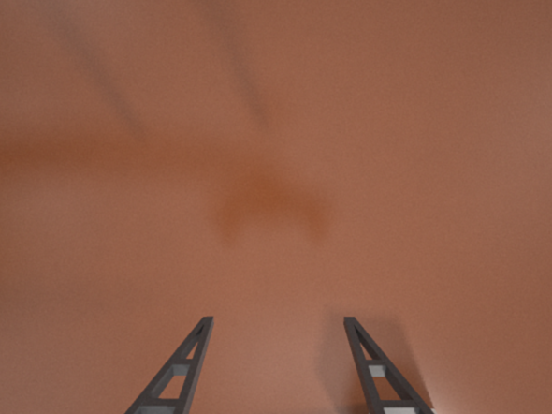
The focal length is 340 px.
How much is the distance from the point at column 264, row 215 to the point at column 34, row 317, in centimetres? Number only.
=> 15.1
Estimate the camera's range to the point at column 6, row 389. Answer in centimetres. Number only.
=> 21.2
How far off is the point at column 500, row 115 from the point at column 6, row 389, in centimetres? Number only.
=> 33.1
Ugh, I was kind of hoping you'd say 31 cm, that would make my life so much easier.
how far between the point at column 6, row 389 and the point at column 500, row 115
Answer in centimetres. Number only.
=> 33.1
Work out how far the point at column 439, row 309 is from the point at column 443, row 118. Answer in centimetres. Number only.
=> 11.1
